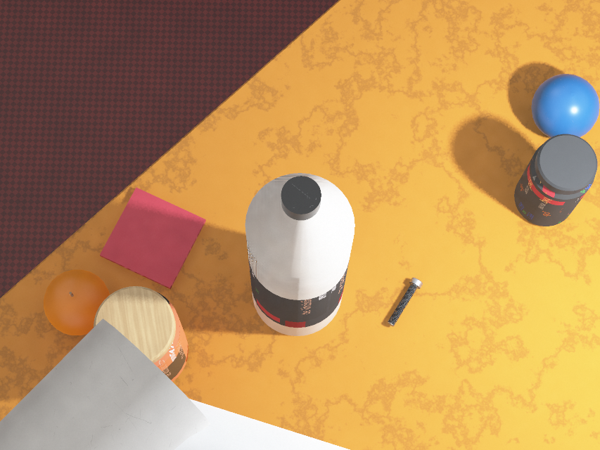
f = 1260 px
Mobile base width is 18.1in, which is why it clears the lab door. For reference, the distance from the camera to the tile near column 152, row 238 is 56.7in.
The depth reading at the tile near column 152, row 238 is 56.7in.
